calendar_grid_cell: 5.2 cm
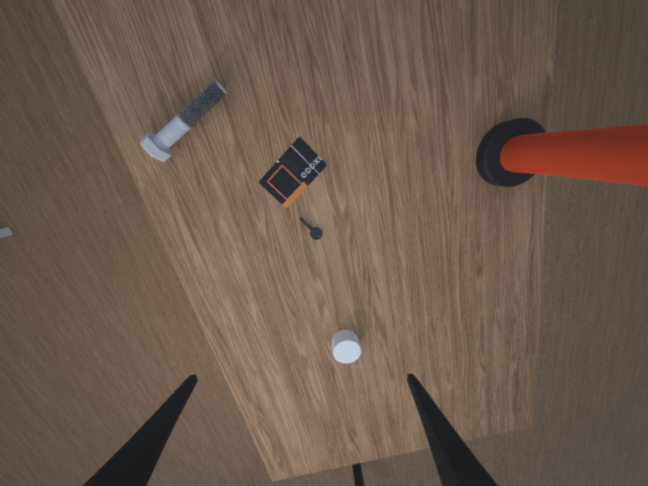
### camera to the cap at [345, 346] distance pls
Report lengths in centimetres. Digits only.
42.7

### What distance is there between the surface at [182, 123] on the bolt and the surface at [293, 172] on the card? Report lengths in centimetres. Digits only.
14.6

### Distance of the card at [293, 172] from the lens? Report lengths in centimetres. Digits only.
36.1

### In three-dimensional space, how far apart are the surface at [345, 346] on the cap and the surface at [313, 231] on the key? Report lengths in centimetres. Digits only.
20.2

